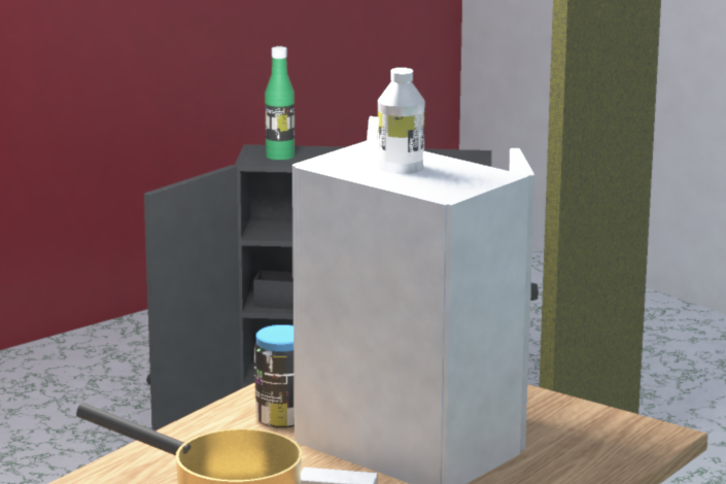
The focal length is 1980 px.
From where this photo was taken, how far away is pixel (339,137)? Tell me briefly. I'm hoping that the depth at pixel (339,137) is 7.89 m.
Pixel (339,137) sits 5.98 m from the camera.
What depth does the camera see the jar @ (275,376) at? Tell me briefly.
The camera is separated from the jar @ (275,376) by 2.98 m.
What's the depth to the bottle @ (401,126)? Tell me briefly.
The camera is separated from the bottle @ (401,126) by 2.77 m.
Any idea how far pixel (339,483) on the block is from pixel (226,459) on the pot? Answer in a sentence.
The vector from pixel (339,483) on the block to pixel (226,459) on the pot has a length of 0.16 m.
